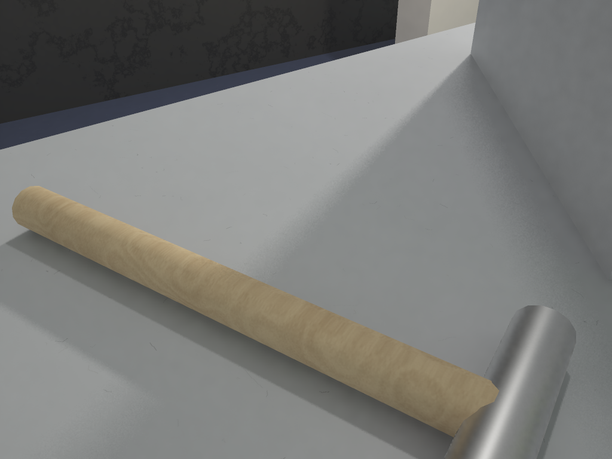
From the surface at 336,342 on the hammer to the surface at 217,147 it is 22.7 cm.
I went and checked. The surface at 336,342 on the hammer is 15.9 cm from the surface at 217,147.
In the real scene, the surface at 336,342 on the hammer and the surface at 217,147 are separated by 15.9 cm, point to point.
